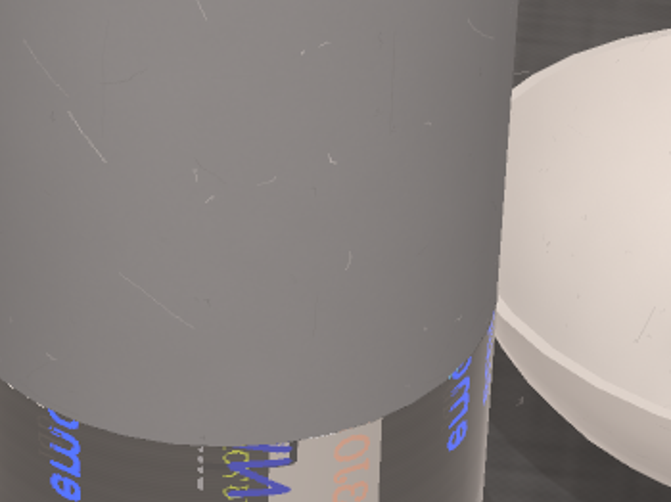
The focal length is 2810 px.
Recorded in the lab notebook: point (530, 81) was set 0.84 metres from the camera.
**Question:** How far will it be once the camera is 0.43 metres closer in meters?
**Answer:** 0.41 metres

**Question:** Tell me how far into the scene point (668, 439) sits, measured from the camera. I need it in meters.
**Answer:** About 0.72 metres

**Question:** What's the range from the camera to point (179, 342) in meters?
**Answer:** About 0.49 metres

